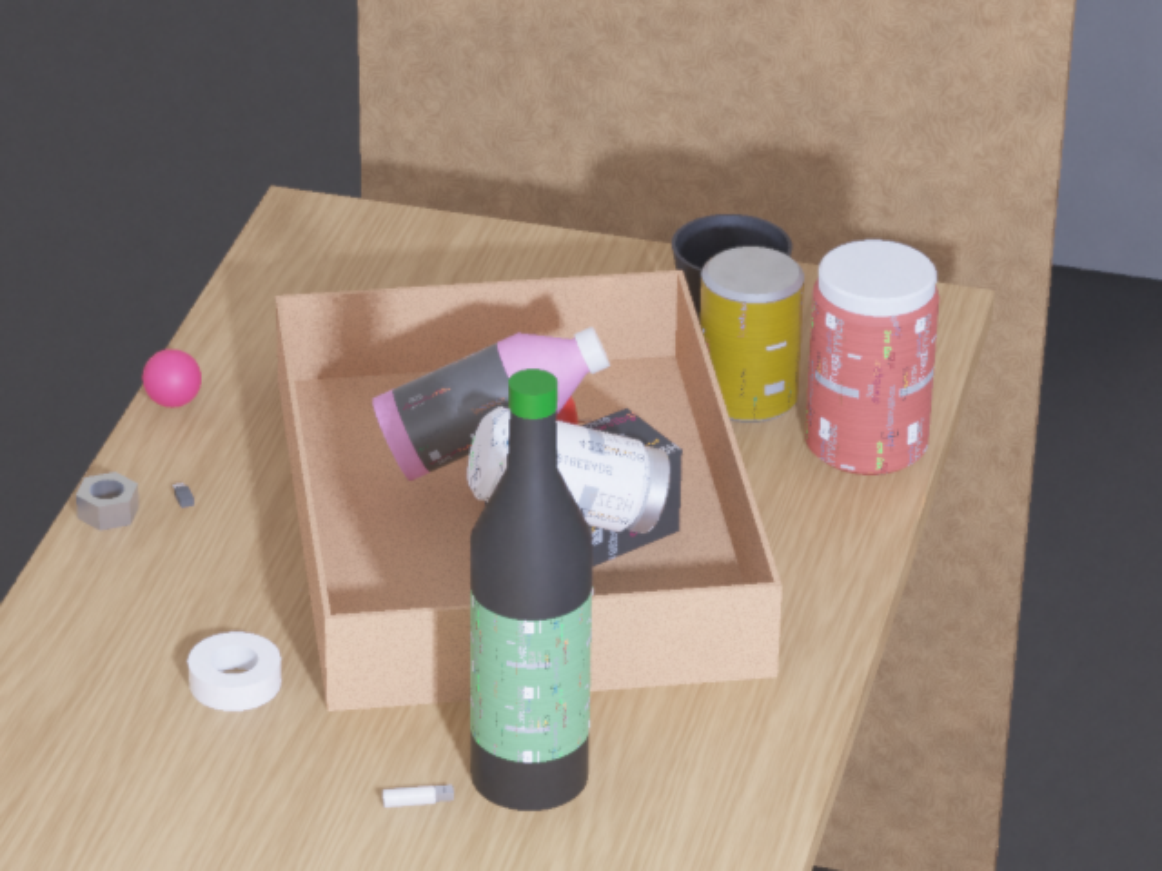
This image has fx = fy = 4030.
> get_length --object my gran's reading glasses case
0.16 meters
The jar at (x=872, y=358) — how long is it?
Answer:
0.17 meters or so.
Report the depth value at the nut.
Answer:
Roughly 2.81 meters.
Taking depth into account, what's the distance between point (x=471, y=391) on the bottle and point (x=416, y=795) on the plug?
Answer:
My estimate is 0.33 meters.
